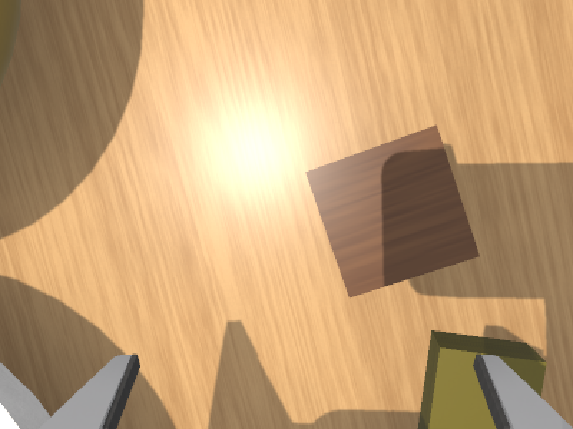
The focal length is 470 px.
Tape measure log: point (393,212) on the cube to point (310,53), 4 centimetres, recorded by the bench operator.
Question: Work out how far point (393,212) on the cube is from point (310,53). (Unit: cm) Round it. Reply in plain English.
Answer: The direct distance between point (393,212) on the cube and point (310,53) works out to 4 centimetres.

